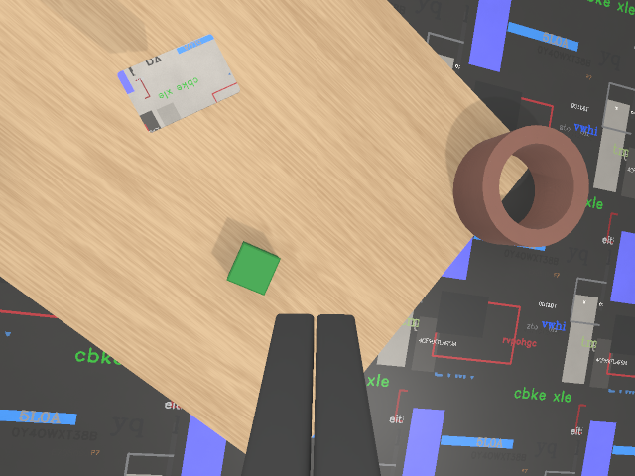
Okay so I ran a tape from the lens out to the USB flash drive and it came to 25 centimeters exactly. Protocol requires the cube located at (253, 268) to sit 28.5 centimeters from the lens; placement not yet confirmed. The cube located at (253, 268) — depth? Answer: 31.5 centimeters
